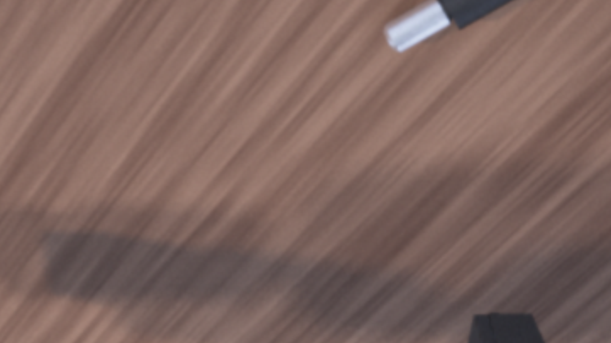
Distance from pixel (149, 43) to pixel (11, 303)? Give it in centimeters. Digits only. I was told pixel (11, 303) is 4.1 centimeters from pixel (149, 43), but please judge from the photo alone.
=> 6.8
